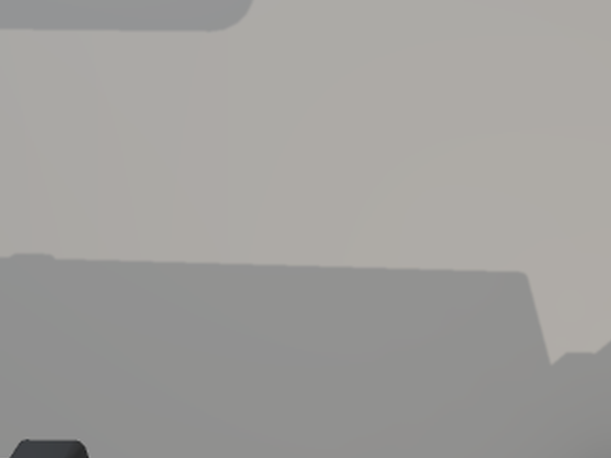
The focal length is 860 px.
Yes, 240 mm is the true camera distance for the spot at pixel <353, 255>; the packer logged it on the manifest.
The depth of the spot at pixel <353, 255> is 240 mm.
